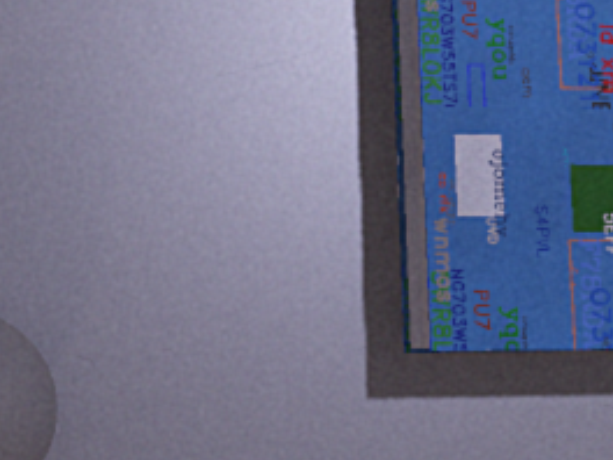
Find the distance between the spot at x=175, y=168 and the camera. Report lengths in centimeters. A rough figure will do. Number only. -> 33
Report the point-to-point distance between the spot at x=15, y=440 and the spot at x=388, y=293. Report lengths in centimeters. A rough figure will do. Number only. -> 14
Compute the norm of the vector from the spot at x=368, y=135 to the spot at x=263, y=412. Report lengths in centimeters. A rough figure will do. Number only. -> 10
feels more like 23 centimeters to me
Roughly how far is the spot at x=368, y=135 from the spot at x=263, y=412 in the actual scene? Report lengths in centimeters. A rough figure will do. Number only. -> 10
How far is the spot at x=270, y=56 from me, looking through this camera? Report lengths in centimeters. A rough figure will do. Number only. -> 34
